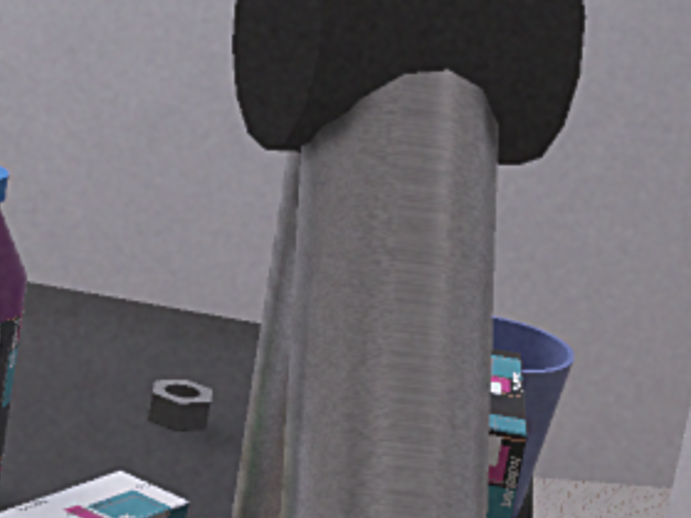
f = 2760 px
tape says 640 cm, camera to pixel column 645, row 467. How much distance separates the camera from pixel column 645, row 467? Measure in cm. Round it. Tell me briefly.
640 cm.
